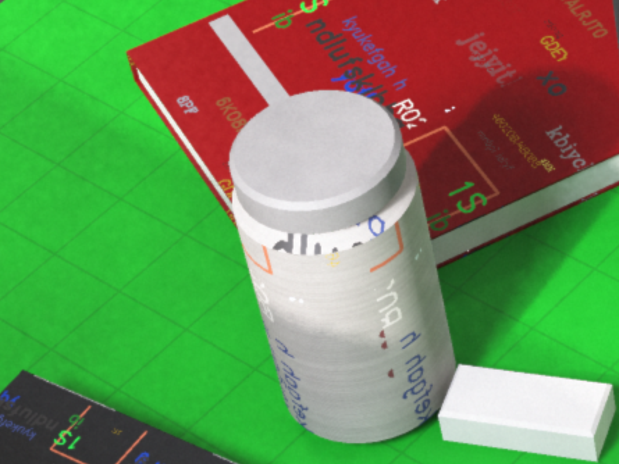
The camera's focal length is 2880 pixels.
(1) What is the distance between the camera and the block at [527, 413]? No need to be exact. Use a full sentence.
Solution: Relative to the camera, the block at [527, 413] sits at a depth of 101 centimetres.
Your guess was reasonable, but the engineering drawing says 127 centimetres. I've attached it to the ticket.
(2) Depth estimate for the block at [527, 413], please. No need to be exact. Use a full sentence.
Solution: The range from the camera to the block at [527, 413] is 127 centimetres.
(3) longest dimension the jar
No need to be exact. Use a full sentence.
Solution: The longest visible dimension of the jar is 16 centimetres.
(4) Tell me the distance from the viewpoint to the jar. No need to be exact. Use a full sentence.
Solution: The jar sits 121 centimetres from the camera.
